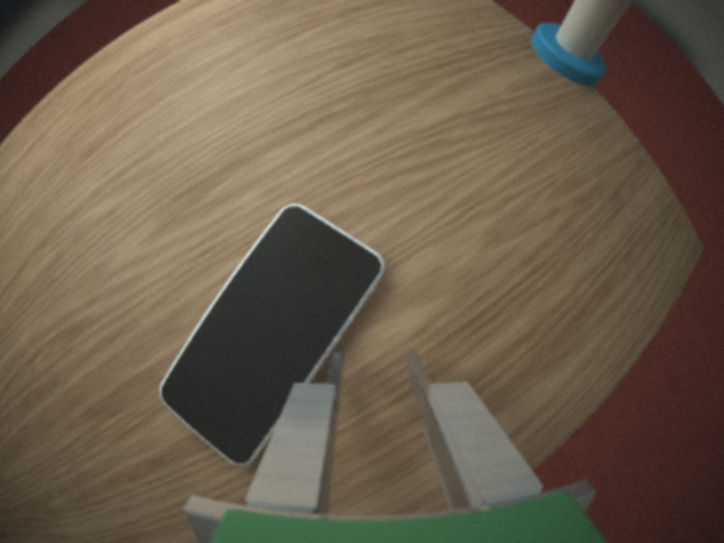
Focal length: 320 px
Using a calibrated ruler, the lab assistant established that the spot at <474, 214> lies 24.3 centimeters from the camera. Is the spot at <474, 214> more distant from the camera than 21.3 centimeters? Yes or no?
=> Yes.
